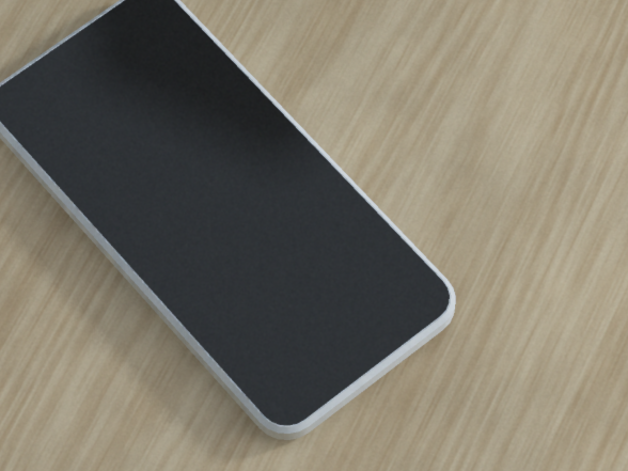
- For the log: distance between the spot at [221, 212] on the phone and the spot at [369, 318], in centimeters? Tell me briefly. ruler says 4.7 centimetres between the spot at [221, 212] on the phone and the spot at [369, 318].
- Based on your figure, 4.7 centimetres.
